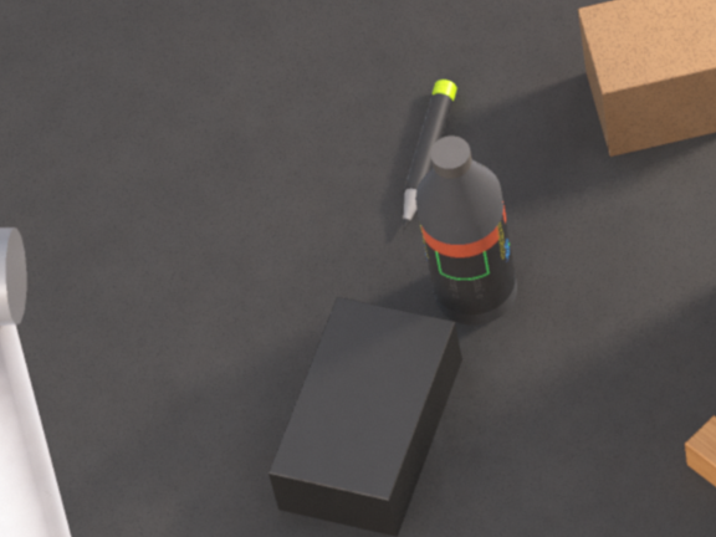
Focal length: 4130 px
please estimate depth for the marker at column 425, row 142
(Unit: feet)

approximately 10.9 feet

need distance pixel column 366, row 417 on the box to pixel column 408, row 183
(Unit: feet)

approximately 0.8 feet

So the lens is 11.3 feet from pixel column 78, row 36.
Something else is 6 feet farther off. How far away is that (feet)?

17.3 feet

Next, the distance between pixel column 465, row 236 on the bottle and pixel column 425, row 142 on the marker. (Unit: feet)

approximately 0.7 feet

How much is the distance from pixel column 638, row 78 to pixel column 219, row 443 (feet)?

approximately 1.4 feet

